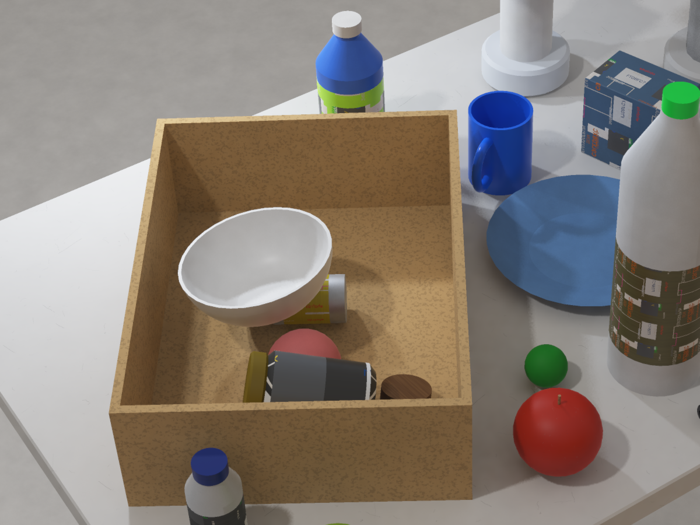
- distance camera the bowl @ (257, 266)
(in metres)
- 1.62m
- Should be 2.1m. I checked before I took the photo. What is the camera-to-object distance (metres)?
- 2.1m
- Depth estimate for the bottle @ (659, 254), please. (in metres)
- 1.85m
